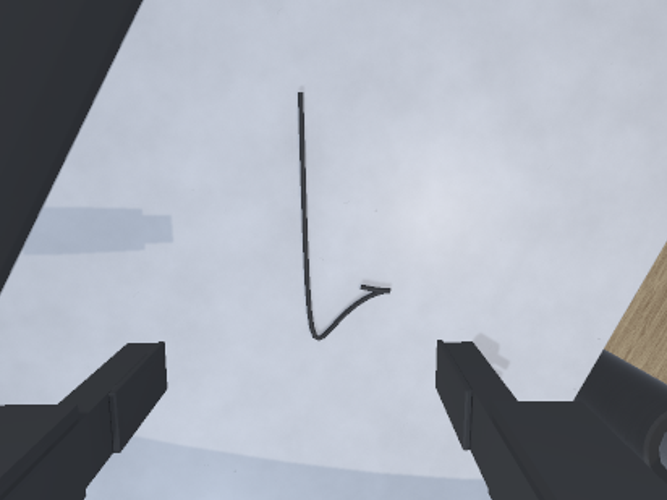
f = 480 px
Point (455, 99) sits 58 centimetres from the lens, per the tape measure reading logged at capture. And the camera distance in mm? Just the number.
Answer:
580
